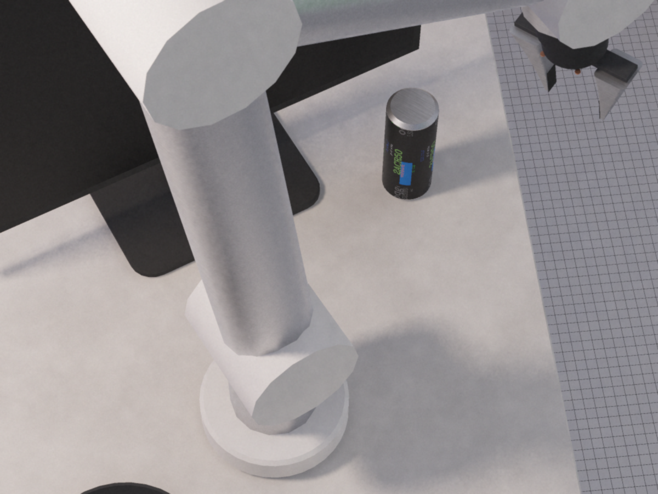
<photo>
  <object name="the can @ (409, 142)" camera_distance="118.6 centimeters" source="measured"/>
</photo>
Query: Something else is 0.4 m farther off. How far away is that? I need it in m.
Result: 1.586 m
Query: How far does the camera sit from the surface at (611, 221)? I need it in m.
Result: About 1.961 m
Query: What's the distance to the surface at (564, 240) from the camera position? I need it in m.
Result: About 1.946 m
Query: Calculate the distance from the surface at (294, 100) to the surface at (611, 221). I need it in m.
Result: About 0.828 m
